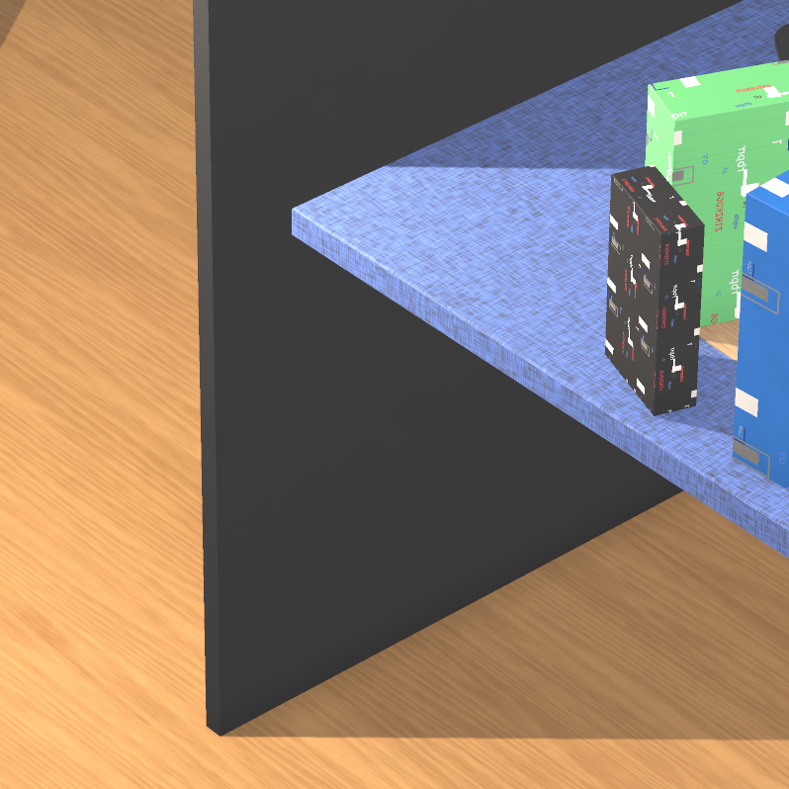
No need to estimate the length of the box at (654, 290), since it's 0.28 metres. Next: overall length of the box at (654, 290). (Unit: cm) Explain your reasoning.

Actual size ~ 28.0 cm (as stated)
There's nothing to calculate: the length is 28.0 cm.
